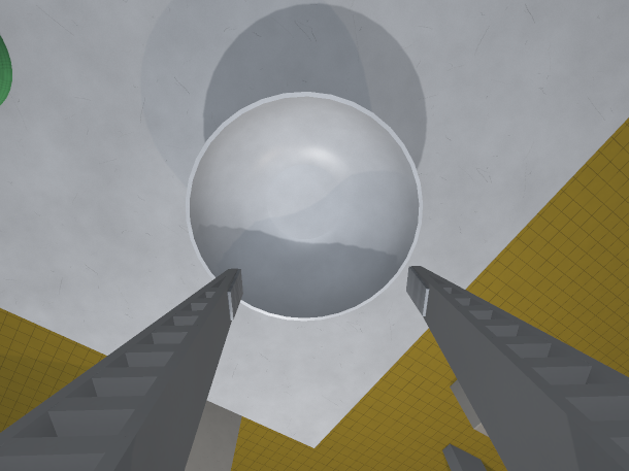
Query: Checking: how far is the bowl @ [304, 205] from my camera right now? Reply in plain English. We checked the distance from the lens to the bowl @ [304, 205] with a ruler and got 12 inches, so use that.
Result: The depth is 12 inches.
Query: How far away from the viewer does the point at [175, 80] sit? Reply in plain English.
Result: The camera is 10.5 inches from the point at [175, 80].
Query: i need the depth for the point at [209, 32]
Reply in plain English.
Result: It's 10.1 inches away.
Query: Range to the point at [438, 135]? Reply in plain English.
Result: 11.5 inches.
